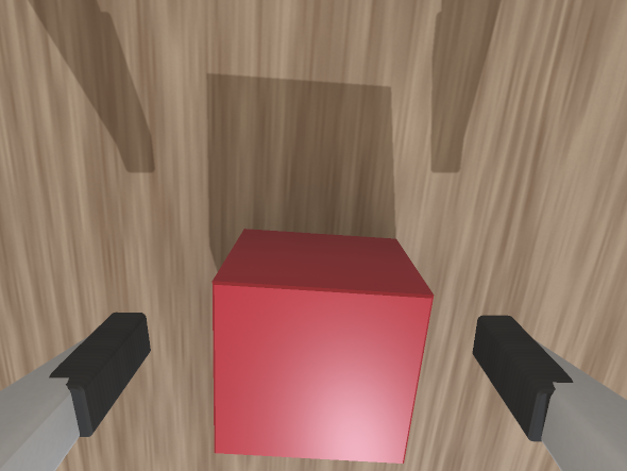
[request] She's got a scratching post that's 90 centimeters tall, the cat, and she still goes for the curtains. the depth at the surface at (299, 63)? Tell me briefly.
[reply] The depth is 12.1 centimeters.
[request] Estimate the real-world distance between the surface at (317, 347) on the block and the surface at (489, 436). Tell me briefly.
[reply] Roughly 11.2 centimeters.
